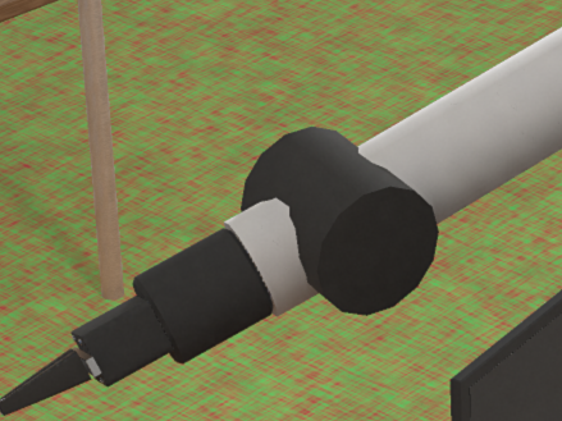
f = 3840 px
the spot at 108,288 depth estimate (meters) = 4.8
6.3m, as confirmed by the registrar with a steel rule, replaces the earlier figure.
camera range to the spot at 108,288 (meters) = 6.3
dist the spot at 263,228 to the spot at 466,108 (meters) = 0.2
